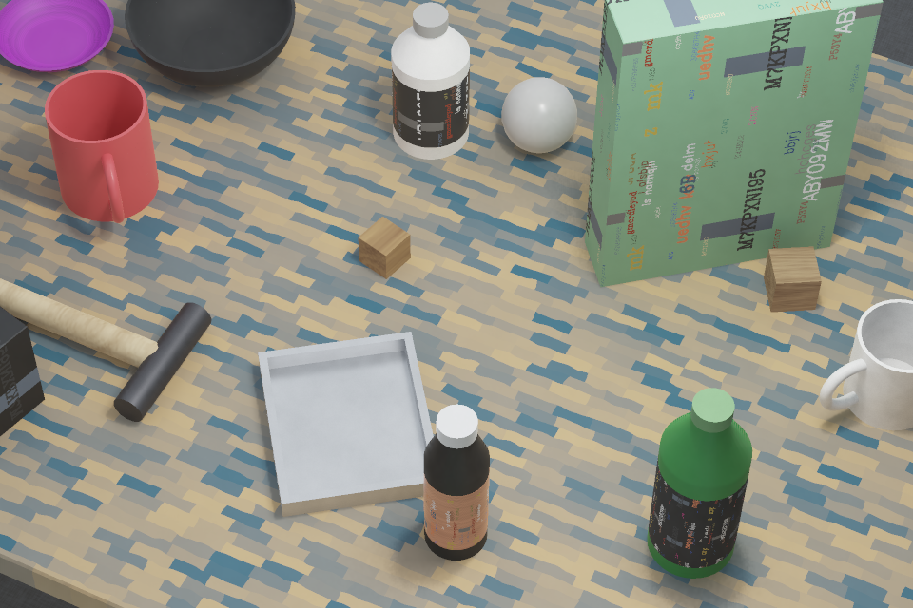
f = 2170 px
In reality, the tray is 0.13 meters wide.
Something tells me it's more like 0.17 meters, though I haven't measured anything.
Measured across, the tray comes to 0.13 meters.
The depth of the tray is 1.74 meters.
